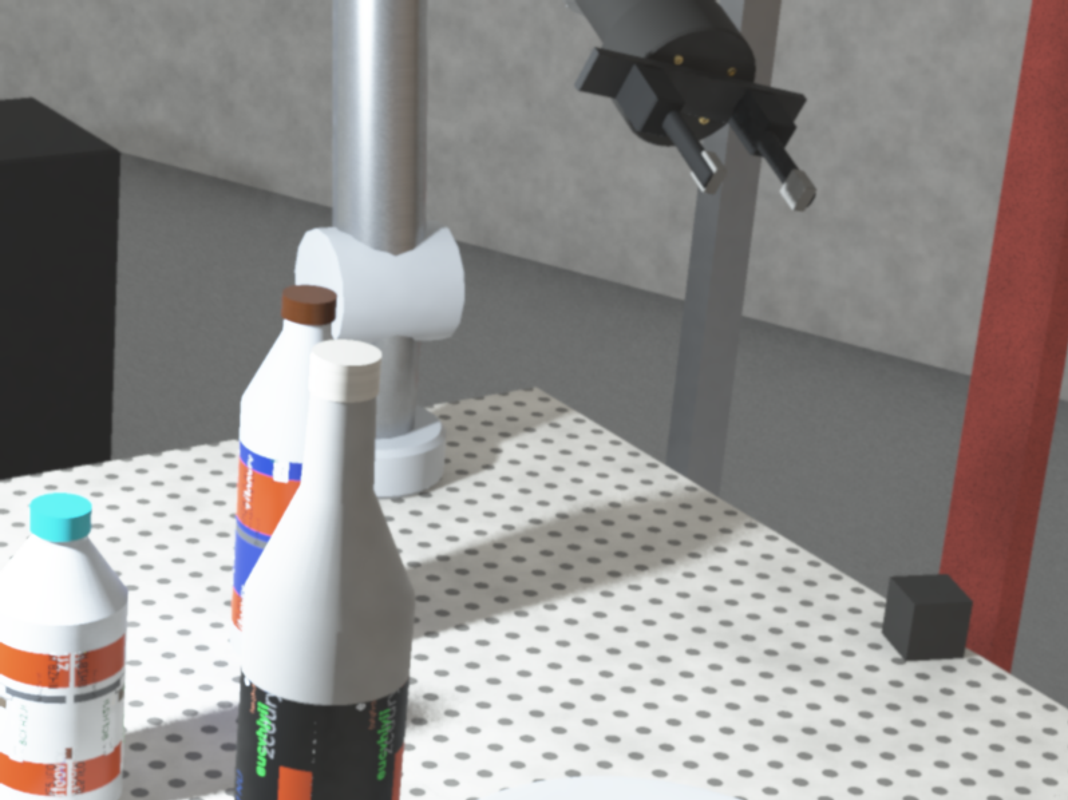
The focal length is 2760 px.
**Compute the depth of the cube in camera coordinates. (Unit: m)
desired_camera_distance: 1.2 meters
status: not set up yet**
1.6 meters

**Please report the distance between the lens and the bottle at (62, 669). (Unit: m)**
1.3 meters

